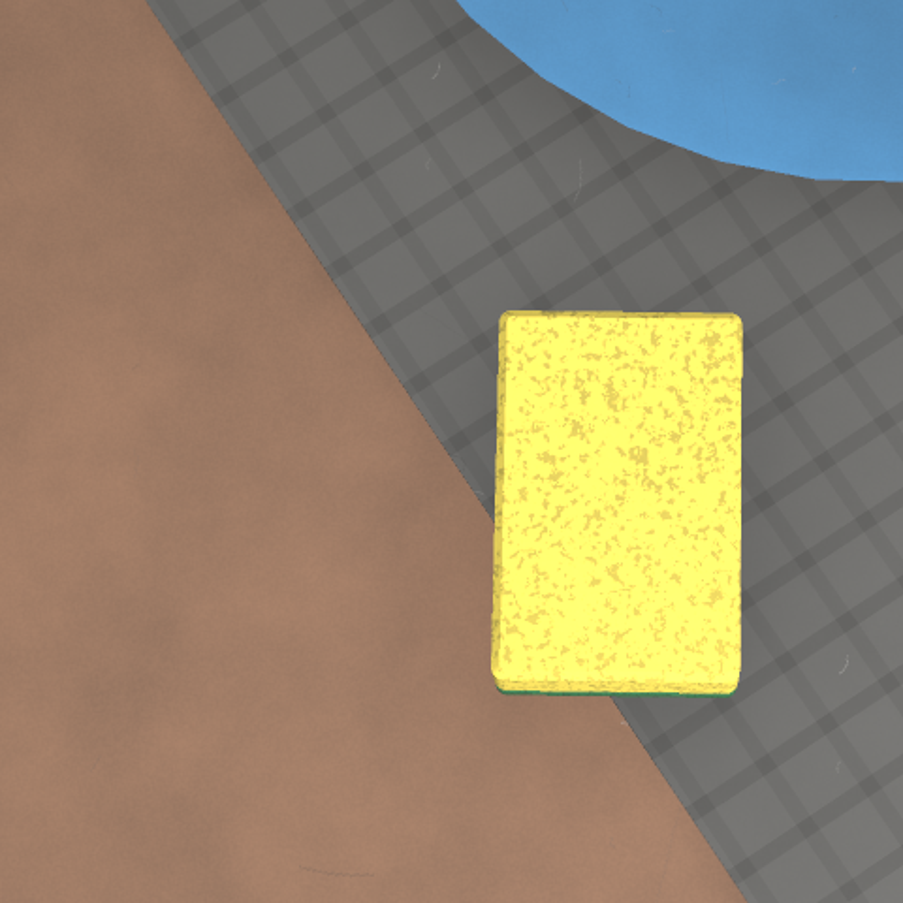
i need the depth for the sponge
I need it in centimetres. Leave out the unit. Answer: 73.8
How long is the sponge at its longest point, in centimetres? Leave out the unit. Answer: 8.9
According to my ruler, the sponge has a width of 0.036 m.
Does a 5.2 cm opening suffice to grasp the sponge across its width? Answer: Yep.
